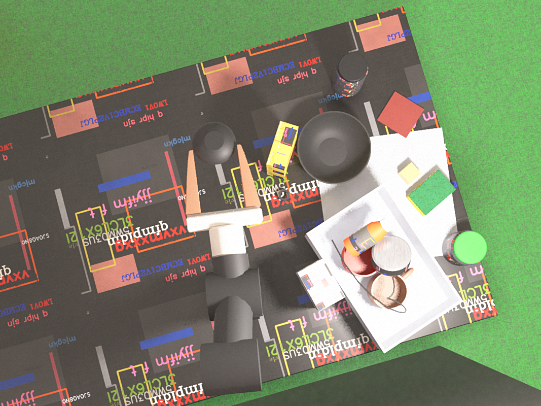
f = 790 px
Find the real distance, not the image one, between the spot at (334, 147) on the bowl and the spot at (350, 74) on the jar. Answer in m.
0.2 m

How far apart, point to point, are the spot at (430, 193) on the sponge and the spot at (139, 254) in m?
0.68 m

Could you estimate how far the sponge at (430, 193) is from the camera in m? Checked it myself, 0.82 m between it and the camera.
0.82 m

